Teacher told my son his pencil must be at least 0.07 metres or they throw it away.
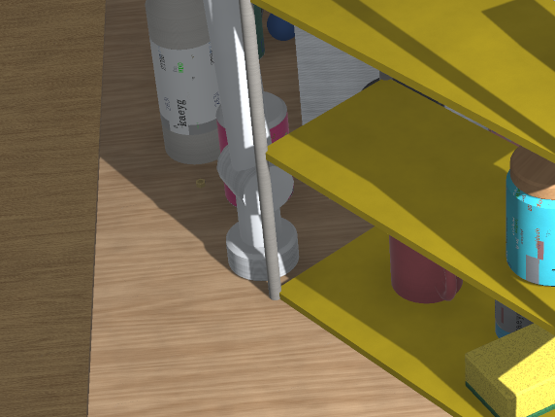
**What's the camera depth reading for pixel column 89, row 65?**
Estimated at 3.64 metres.

